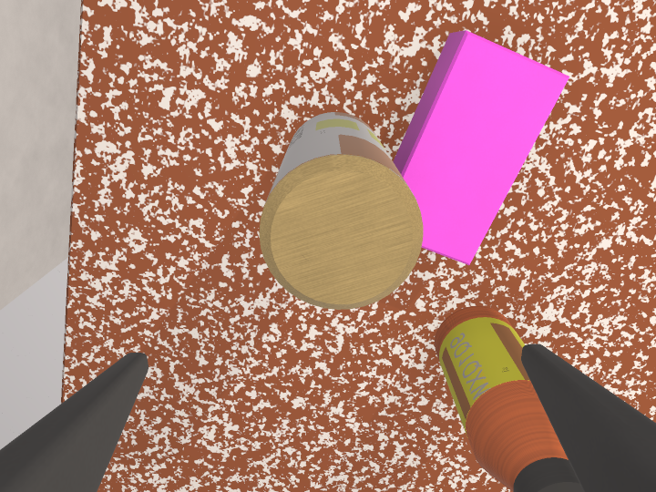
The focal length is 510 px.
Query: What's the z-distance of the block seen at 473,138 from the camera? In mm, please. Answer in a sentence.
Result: The range from the camera to the block seen at 473,138 is 247mm.
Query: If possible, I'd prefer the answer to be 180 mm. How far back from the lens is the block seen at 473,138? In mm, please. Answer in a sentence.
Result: The depth at the block seen at 473,138 is 247mm.
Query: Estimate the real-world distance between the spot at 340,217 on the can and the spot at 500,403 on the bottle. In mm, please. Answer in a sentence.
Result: From the spot at 340,217 on the can to the spot at 500,403 on the bottle it is 137mm.
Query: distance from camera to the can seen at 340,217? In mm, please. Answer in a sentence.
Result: The z-distance from the camera to the can seen at 340,217 is 157mm.
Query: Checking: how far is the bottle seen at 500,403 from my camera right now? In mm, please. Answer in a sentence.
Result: The camera is separated from the bottle seen at 500,403 by 236mm.
